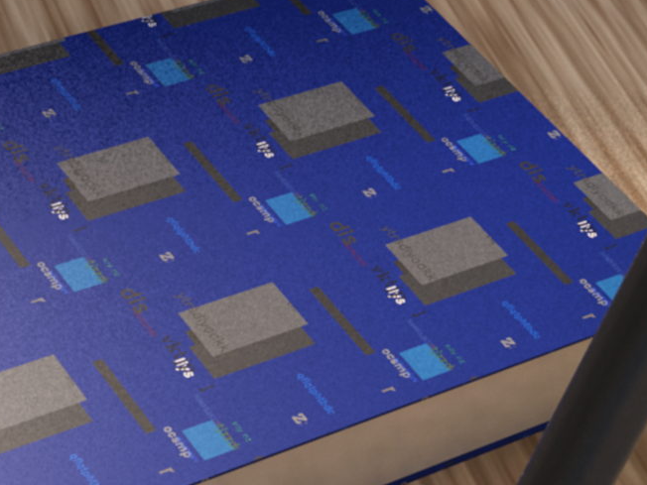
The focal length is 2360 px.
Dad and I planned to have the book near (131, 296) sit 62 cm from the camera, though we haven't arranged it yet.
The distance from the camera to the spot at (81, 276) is 56 cm.
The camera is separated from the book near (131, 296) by 55 cm.
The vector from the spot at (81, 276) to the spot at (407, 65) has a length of 13 cm.
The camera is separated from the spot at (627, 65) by 70 cm.
